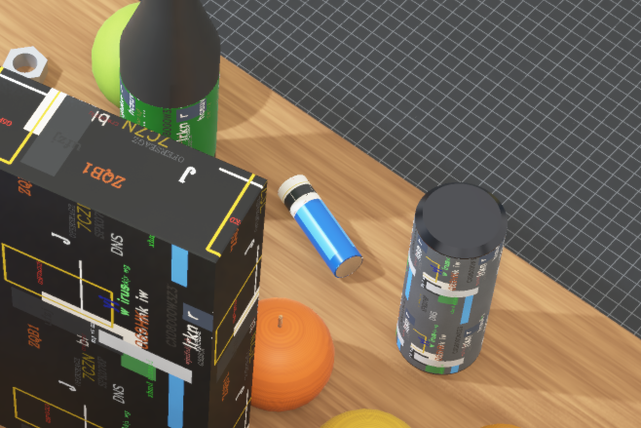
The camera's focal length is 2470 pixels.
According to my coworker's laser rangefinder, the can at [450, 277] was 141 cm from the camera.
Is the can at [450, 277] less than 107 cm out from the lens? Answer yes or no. no
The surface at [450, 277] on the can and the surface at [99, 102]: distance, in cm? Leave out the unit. 31
